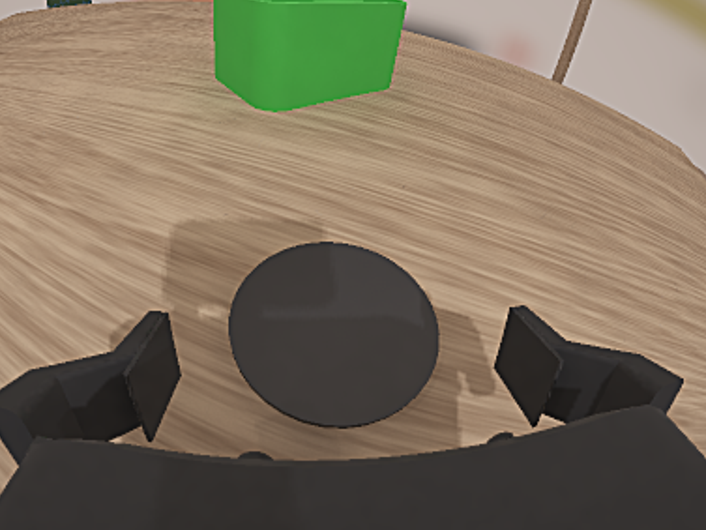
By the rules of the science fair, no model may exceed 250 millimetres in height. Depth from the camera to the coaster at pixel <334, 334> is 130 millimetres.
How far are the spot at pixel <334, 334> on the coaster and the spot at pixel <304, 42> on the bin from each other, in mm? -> 183 millimetres
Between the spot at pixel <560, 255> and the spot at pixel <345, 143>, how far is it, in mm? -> 145 millimetres
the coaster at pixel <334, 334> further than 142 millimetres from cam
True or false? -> false
